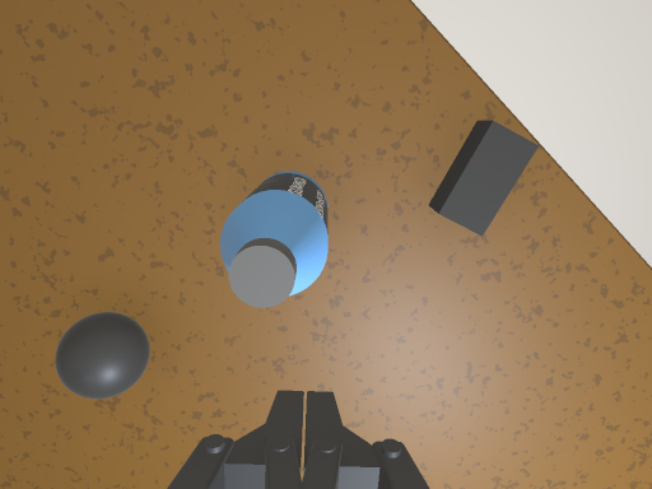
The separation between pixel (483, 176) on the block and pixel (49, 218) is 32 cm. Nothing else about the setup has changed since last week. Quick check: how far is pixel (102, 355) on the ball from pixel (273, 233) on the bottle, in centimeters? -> 18.2cm
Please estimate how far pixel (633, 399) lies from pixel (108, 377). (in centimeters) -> 42.3cm
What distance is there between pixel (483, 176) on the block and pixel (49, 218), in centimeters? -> 32cm
